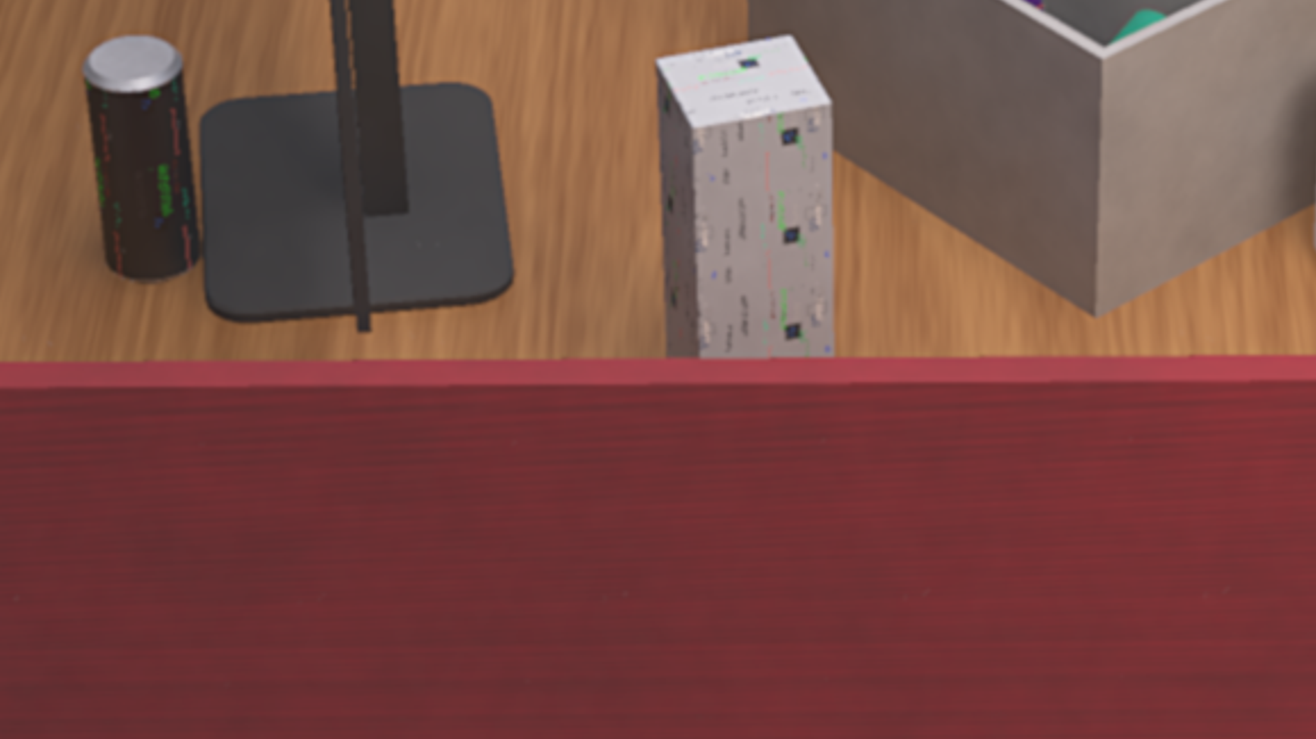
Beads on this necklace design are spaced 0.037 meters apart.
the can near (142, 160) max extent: 0.14 meters
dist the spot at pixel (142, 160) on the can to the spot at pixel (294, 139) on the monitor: 0.17 meters
